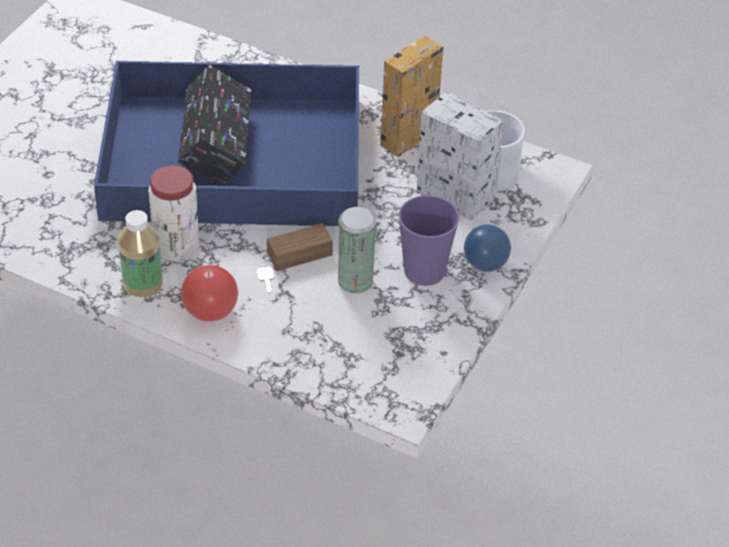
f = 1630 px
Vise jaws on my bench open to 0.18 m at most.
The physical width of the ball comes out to 0.07 m.
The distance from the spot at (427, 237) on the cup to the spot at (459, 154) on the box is 0.18 m.
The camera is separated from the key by 2.44 m.
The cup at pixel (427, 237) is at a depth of 2.34 m.
